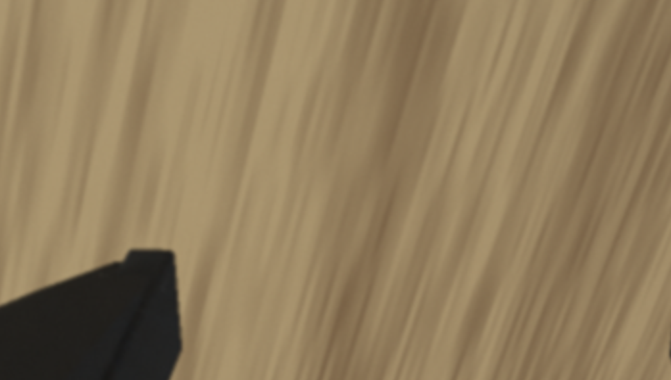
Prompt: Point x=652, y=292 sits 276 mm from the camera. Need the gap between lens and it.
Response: 276 mm

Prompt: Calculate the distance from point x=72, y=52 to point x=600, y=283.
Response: Approximately 142 mm

